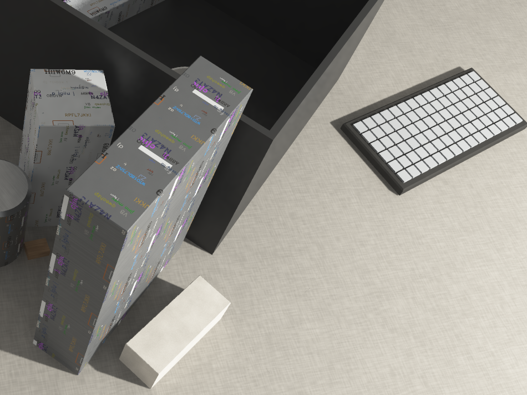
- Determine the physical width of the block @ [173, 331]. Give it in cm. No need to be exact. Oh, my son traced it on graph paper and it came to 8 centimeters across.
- 8 centimeters wide.
